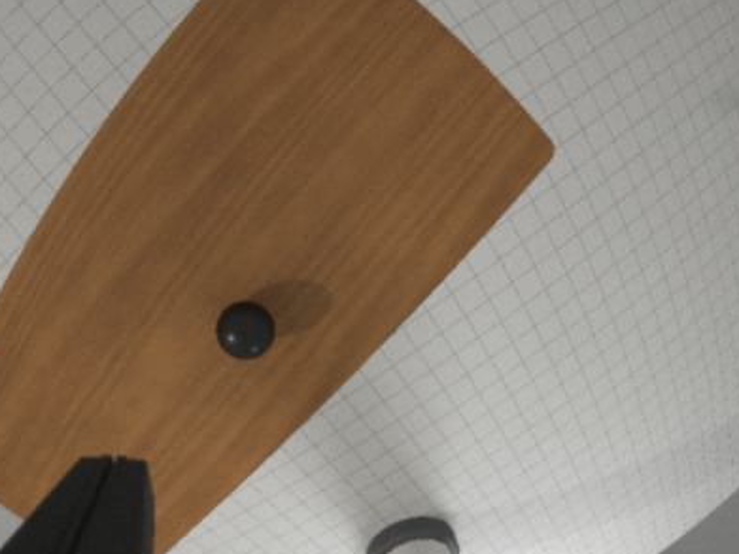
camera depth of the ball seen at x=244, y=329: 0.308 m
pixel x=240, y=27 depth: 0.289 m
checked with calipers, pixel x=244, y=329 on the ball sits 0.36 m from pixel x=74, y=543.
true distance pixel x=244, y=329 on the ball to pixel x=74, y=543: 0.36 m
